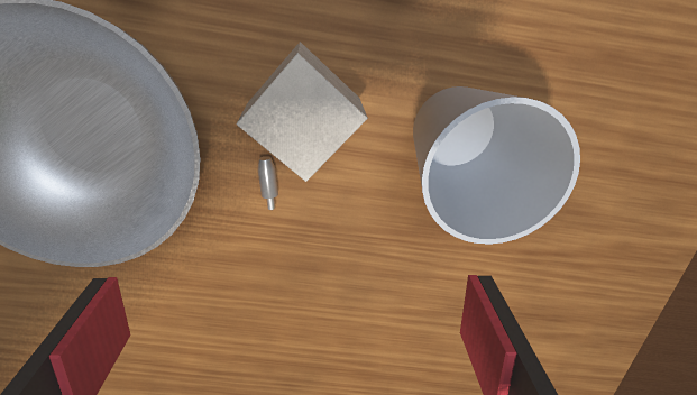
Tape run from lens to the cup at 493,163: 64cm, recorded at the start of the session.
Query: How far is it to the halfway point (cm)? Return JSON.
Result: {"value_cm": 32}
